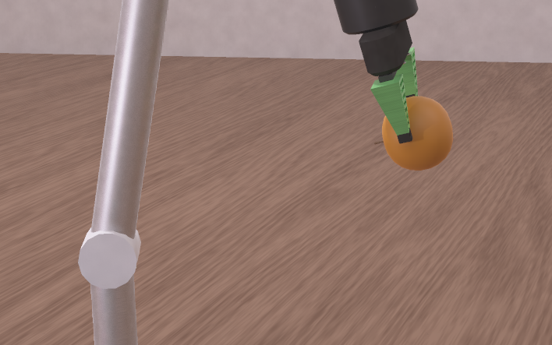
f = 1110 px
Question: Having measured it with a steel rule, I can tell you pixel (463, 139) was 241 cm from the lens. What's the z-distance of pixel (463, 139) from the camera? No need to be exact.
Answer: 241 cm

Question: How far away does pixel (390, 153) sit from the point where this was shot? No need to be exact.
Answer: approximately 109 cm

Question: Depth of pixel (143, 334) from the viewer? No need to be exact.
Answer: approximately 131 cm

